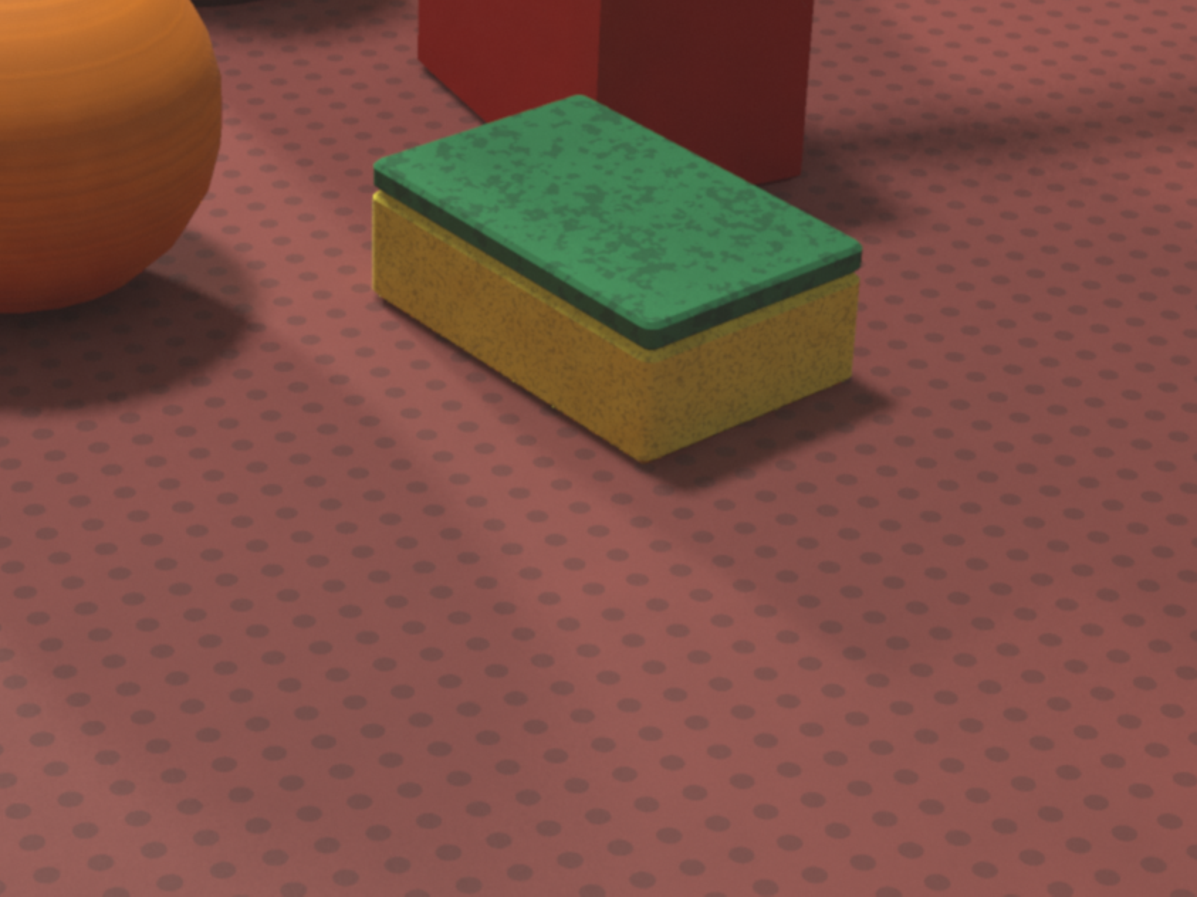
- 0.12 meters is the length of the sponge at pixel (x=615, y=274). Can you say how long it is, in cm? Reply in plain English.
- 12 centimeters, as you mentioned.
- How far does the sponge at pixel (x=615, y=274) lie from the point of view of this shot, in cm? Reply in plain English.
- 71.8 centimeters.
